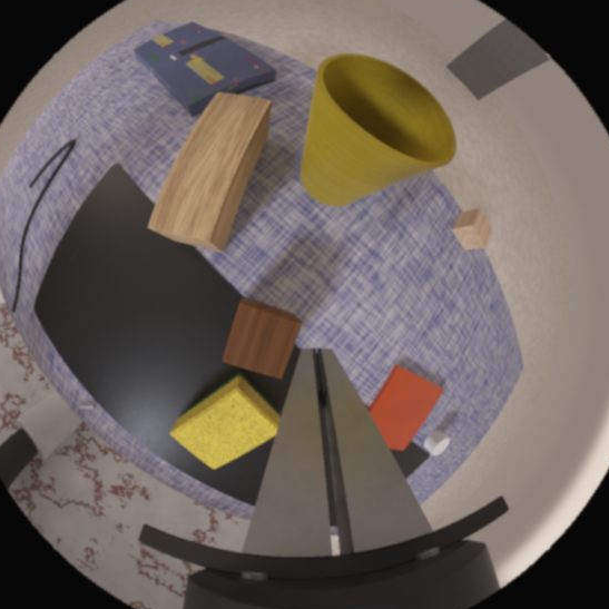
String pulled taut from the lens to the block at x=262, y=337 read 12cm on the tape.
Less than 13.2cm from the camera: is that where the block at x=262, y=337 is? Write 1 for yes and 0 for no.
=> 1
